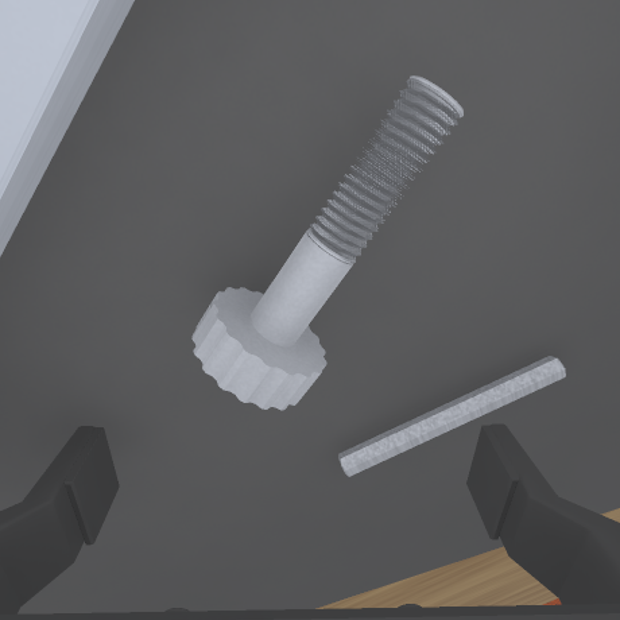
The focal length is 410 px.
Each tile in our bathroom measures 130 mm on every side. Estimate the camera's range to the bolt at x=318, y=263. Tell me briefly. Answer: Its depth is about 79 mm.
